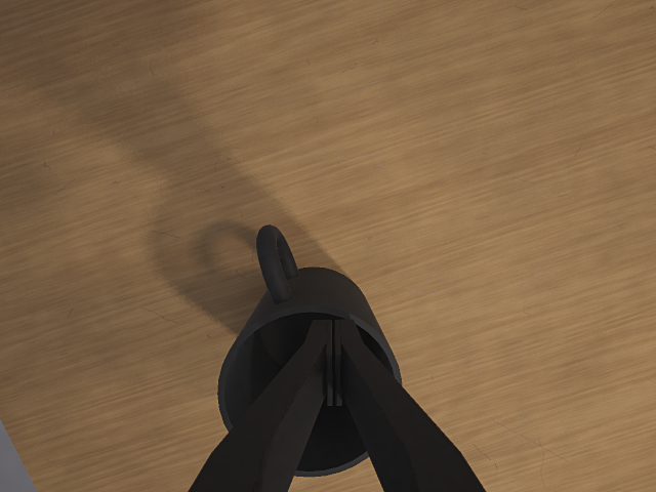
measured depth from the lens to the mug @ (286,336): 0.22 m
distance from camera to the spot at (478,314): 0.226 m
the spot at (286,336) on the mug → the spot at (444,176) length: 0.158 m
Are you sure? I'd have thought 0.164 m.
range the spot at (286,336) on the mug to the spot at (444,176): 0.158 m
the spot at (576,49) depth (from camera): 0.204 m
